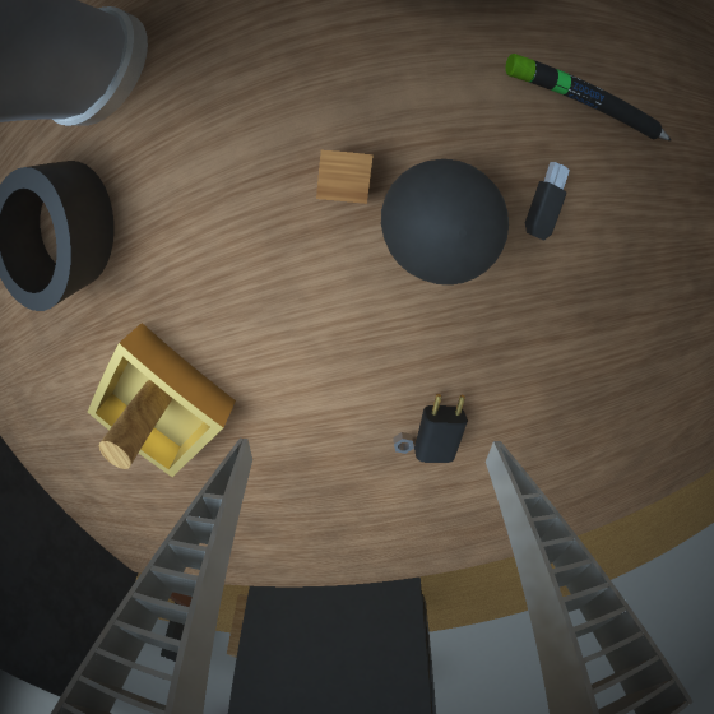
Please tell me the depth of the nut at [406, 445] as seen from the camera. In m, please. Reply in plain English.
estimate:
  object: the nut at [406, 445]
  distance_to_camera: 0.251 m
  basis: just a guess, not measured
0.286 m, roughly.
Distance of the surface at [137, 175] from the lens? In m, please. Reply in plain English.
That's 0.174 m.
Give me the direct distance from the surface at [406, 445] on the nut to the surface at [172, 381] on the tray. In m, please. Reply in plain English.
About 0.195 m apart.
